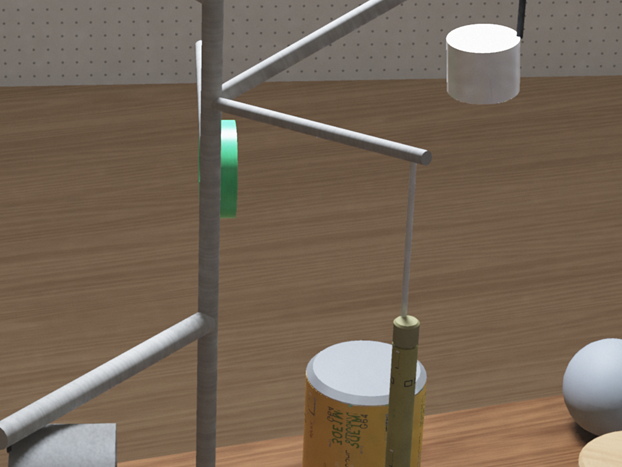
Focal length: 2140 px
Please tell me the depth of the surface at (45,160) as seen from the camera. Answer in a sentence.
It's about 348.8 cm away.
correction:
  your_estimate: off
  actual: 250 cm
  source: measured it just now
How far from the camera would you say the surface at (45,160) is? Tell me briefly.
250 cm from the camera.
